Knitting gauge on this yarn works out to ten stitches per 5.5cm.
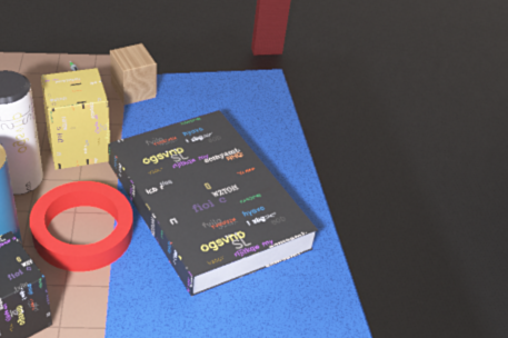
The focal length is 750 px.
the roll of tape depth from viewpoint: 73.3cm
